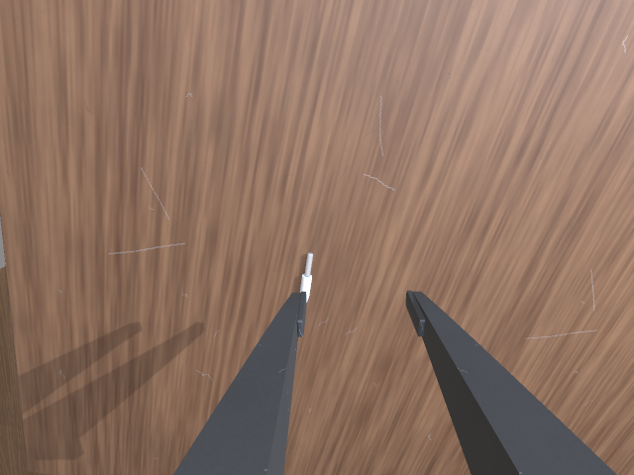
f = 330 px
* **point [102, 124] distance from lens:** 8.1 in
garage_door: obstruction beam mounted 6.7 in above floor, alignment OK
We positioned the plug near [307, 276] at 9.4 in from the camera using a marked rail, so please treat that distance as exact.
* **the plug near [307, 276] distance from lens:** 9.4 in
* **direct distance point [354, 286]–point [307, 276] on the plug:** 1.4 in
